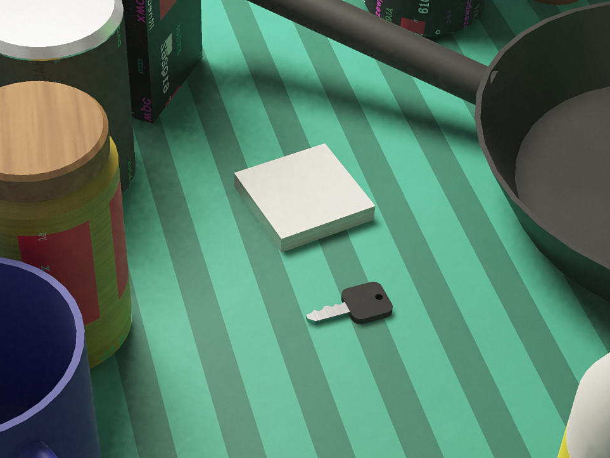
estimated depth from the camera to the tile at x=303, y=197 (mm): 678
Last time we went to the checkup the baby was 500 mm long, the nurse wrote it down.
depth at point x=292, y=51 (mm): 783
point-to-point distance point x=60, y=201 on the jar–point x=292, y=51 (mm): 289
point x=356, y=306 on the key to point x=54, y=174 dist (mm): 181
